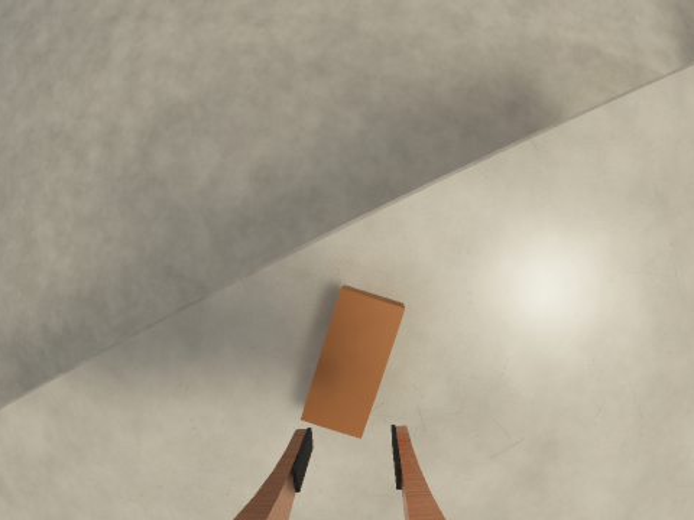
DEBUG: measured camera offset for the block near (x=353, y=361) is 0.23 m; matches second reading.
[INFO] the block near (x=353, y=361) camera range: 0.23 m
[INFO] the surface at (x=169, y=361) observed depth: 0.26 m
